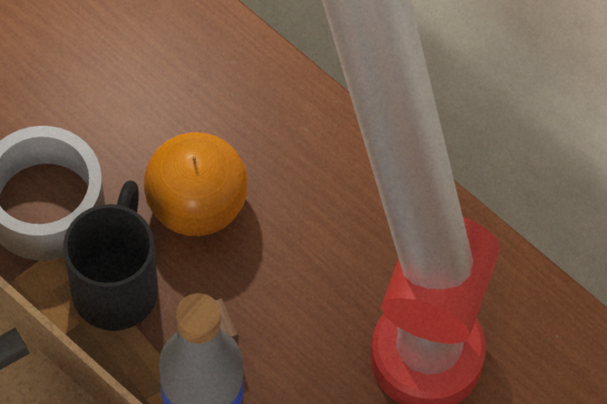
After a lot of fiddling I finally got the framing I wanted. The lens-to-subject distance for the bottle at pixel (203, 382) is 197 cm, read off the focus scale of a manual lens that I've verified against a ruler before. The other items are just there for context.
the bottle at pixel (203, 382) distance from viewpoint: 197 cm
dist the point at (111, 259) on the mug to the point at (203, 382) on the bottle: 28 cm
